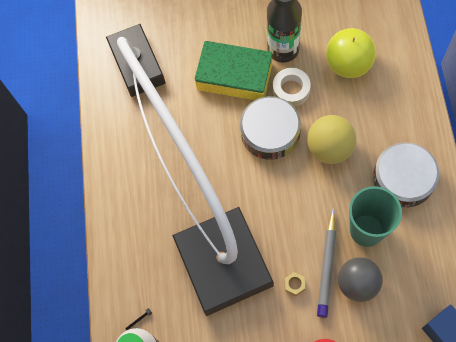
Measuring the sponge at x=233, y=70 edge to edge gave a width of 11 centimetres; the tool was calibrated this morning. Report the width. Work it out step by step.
True size = 11.0 cm (as stated)
Answer: 11.0 cm
